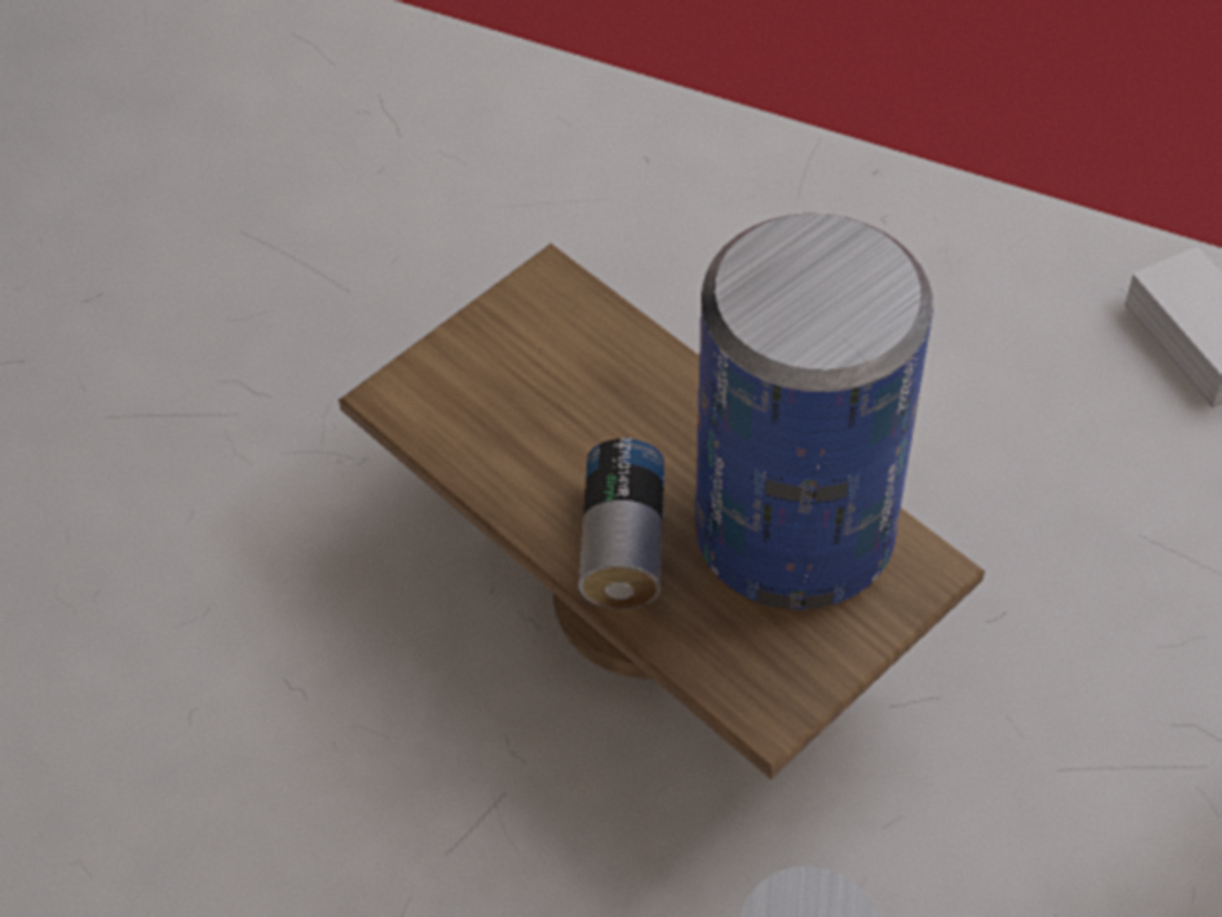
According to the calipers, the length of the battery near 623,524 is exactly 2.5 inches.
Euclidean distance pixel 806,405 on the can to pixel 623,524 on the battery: 4.6 inches.
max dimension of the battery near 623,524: 2.5 inches.
